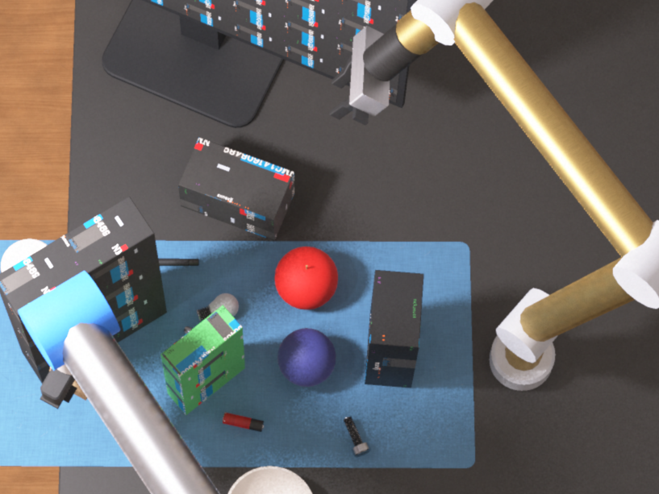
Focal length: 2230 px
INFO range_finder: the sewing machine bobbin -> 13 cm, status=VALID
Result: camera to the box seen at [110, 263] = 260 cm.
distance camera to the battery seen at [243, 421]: 282 cm
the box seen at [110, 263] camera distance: 260 cm
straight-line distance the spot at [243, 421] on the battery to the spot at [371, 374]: 17 cm
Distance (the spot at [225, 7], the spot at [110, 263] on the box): 42 cm
